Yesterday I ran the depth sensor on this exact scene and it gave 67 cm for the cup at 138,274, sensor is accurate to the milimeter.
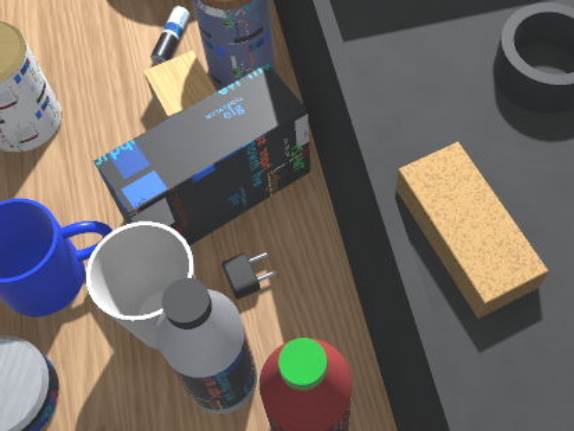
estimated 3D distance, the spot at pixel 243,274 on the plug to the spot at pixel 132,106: 22.5 cm
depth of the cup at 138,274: 67 cm
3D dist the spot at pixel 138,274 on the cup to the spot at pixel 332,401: 22 cm
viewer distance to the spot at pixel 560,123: 76.2 cm
